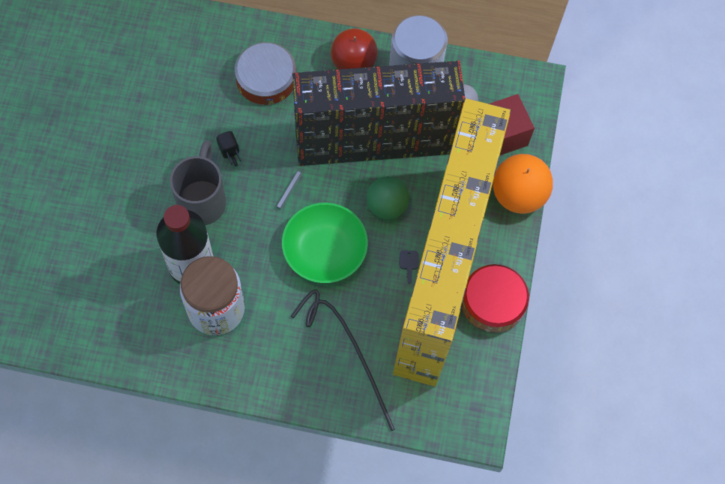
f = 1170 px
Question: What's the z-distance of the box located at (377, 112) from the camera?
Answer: 1.48 metres.

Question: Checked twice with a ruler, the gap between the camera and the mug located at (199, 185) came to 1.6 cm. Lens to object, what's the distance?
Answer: 1.6 cm can't be right. It looks like about 1.59 metres.

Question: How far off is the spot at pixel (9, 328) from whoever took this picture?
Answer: 1.51 metres.

